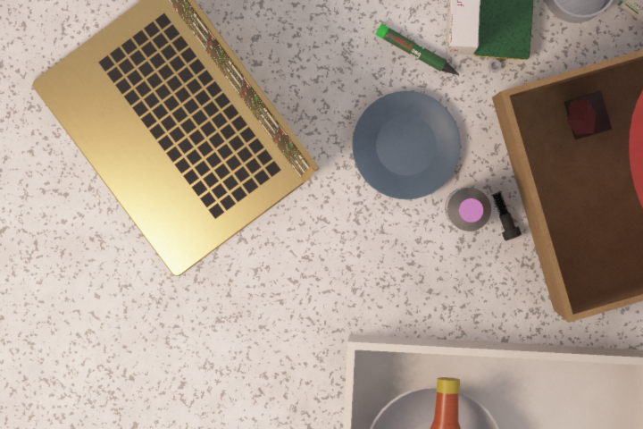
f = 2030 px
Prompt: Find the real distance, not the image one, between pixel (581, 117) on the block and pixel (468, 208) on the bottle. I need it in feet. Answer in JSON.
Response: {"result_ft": 0.7}

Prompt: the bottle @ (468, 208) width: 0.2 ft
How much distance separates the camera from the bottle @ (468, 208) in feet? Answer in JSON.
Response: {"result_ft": 8.6}

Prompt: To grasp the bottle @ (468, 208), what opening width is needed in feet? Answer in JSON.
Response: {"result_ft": 0.2}

